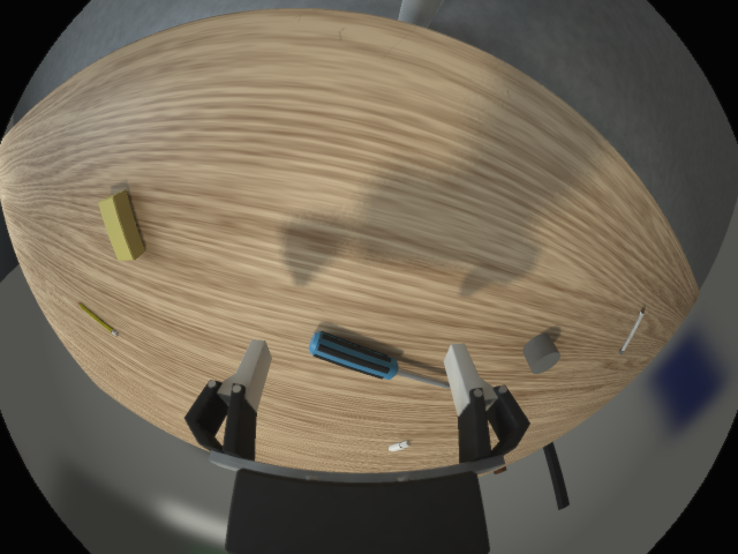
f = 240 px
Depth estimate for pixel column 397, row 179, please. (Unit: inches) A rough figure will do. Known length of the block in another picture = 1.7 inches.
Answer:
About 5 inches.
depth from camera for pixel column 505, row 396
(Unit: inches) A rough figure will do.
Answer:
About 4 inches.
